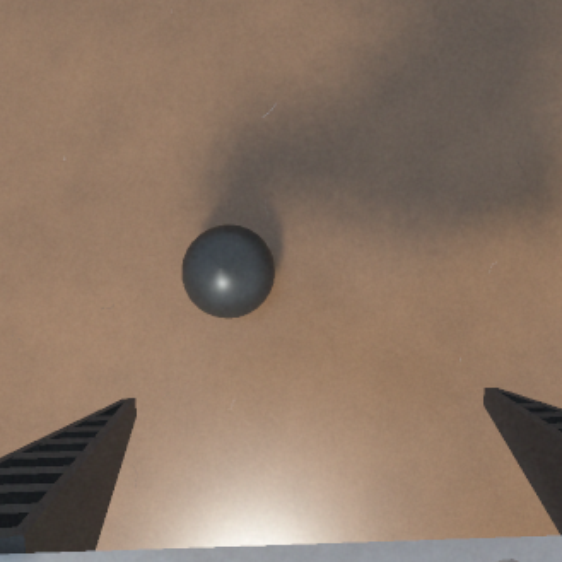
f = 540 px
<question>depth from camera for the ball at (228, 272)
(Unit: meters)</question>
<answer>0.186</answer>
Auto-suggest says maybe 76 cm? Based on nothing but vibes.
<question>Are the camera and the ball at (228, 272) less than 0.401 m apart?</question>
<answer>Yes.</answer>
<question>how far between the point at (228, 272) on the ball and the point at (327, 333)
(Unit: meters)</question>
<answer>0.054</answer>
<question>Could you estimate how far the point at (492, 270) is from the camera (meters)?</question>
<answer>0.215</answer>
